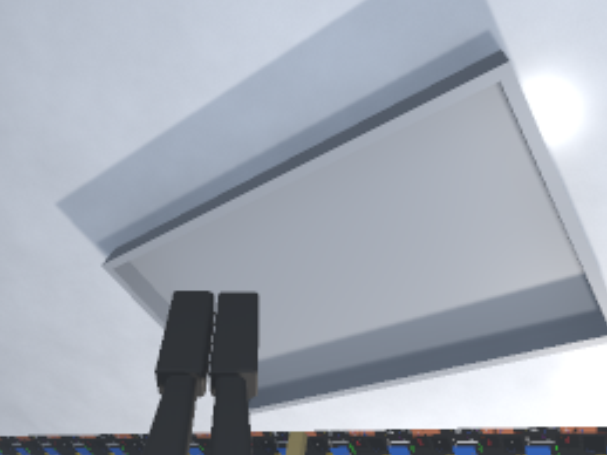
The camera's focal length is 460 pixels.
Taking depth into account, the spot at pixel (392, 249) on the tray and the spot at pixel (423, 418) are 6.4 in apart.
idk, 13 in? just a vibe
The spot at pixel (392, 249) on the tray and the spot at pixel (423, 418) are 6.4 in apart.
